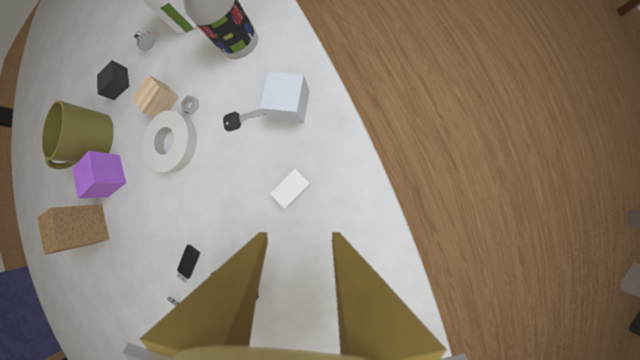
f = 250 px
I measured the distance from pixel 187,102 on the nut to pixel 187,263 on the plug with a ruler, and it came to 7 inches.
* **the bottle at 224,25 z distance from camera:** 7 inches
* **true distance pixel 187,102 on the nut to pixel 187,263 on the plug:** 7 inches
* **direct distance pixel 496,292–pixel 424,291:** 34 inches
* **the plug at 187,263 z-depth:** 9 inches
